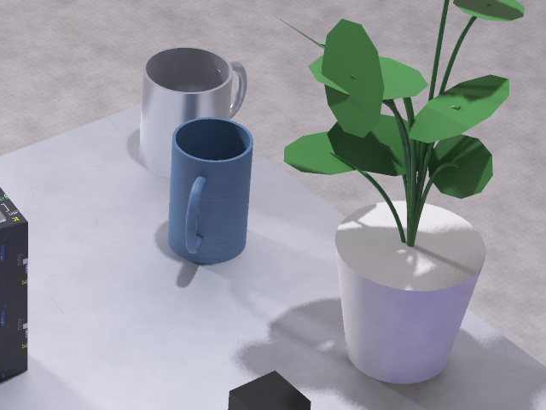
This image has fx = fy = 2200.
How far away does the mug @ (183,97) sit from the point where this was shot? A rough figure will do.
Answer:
Around 212 centimetres.
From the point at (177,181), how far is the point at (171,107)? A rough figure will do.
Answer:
Around 12 centimetres.
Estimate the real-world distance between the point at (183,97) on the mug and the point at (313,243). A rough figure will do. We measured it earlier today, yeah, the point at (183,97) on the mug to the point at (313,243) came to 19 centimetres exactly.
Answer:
19 centimetres.
